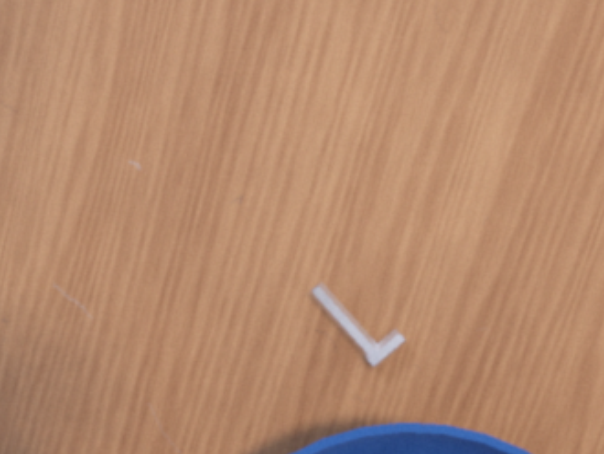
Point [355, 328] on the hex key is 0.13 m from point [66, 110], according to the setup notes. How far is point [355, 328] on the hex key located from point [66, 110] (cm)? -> 13cm
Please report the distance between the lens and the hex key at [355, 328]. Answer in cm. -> 25cm
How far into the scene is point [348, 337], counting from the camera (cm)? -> 25.6cm
